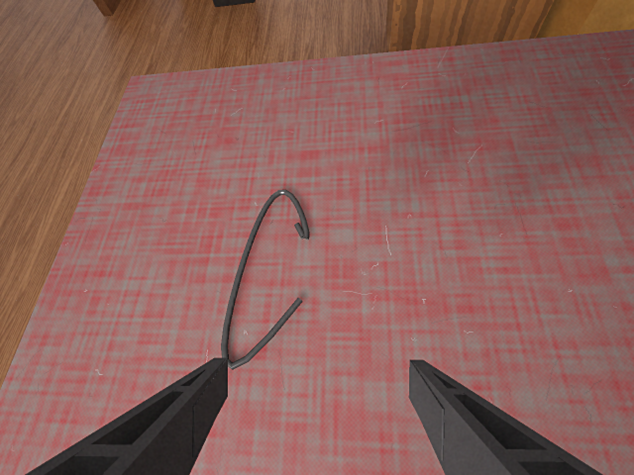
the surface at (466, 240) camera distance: 0.245 meters
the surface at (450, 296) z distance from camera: 0.228 meters
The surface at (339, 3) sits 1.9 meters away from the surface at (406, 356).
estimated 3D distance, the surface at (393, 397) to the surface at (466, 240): 0.125 meters
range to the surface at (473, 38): 1.288 meters
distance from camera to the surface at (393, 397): 0.207 meters
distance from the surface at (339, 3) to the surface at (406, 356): 1.9 meters
